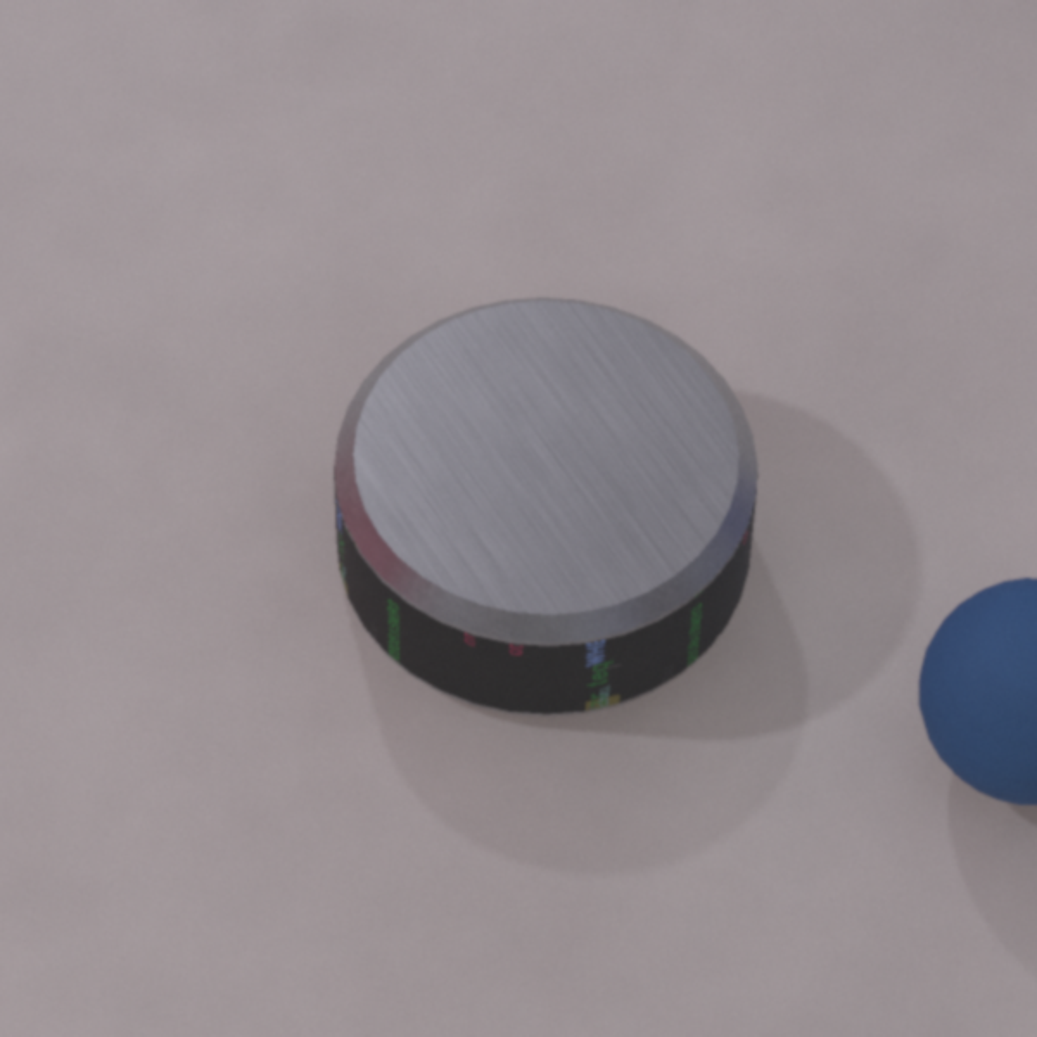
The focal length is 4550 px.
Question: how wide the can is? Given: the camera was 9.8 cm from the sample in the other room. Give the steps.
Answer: Depth ≈ 90.6 cm
Opposite edges: (334, 491), (752, 521)
Size in pixels = √((752 − 334)² + (521 − 491)²) = 419 px
Physical size = depth × size in pixels / focal length = 90.6 × 419 / 4550 = 8.3 cm
